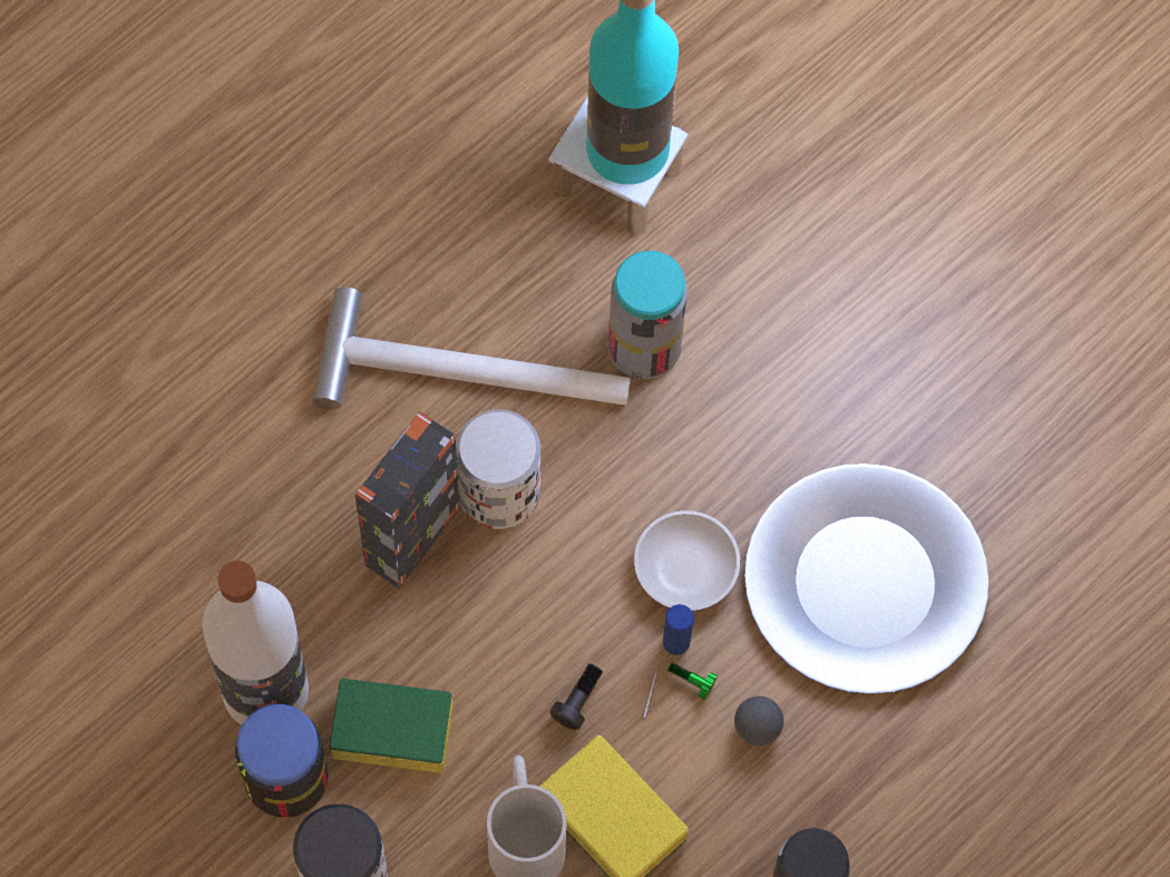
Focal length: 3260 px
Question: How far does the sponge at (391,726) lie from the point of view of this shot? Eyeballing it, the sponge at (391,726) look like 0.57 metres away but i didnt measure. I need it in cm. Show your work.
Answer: Real size: about 6.9 cm
Edges: (386, 764), (396, 686)
Size in pixels = sqrt((396 - 386)^2 + (764 - 686)^2) = 79 px
Depth = focal length * real size / size in pixels = 3260 * 6.9 / 79 = 284.7 cm
